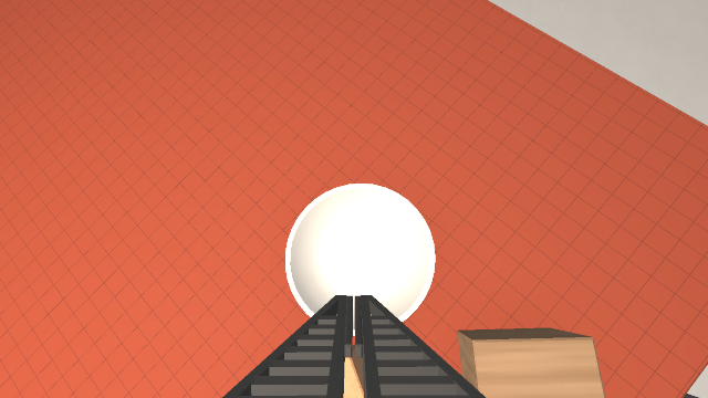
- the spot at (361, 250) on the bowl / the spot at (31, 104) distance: 30.9 centimetres
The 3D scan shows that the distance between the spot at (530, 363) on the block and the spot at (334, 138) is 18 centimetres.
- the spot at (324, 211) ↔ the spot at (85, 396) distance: 20 centimetres
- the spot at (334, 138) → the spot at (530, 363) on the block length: 18 centimetres
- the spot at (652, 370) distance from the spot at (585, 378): 7.7 centimetres
